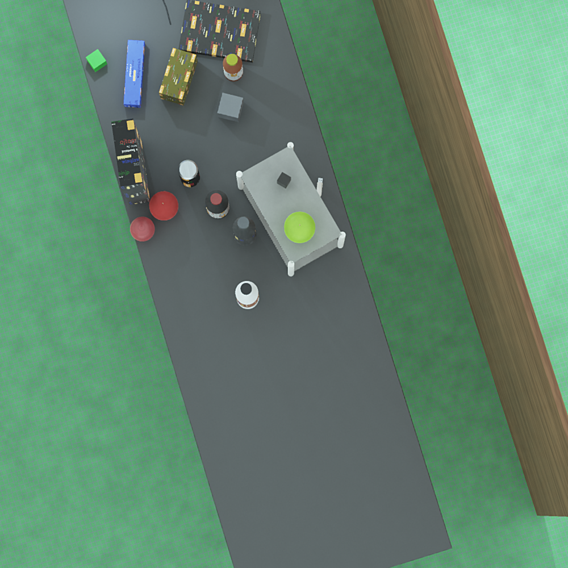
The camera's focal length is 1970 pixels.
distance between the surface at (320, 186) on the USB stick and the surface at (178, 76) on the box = 0.48 m
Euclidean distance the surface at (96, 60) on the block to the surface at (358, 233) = 1.06 m
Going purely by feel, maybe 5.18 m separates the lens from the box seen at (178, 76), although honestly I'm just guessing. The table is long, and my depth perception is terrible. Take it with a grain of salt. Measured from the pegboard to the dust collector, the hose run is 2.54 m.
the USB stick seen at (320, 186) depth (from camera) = 5.34 m
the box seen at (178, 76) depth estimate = 5.31 m
